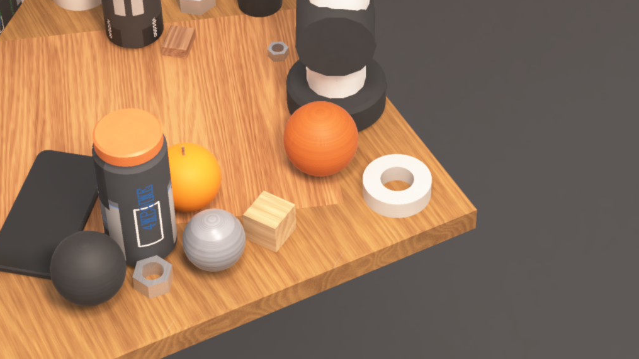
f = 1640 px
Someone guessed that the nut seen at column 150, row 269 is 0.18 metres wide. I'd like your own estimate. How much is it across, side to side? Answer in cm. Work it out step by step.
Distance from the camera ≈ 146.0 cm
Edge pixels: (133, 282), (173, 270)
Apparent size = √((173 − 133)² + (282 − 270)²) = 42 px
Actual size = distance from the camera × apparent size / focal length = 146.0 × 42 / 1640 = 3.7 cm
